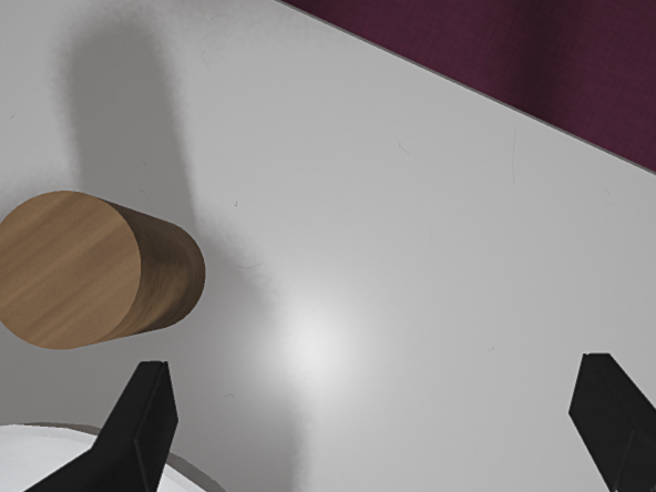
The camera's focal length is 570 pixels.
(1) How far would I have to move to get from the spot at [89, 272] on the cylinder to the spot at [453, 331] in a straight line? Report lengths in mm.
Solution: about 144 mm
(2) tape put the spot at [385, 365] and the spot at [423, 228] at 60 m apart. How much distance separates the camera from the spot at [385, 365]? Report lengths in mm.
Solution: about 237 mm
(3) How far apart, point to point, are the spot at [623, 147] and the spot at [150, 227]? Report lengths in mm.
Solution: about 1179 mm
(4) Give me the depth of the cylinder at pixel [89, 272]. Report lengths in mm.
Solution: about 170 mm
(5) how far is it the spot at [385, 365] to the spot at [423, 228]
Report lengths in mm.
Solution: I think there's been a mix-up: it looks like 60 mm, not 60 m.
